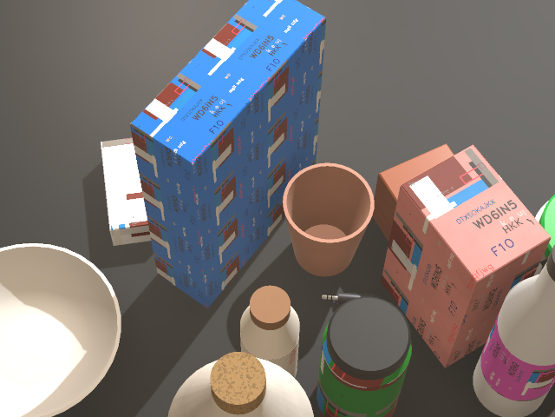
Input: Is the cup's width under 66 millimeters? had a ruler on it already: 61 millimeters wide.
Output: yes
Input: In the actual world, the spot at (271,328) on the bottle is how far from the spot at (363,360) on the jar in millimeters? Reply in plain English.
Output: I get 63 millimeters.
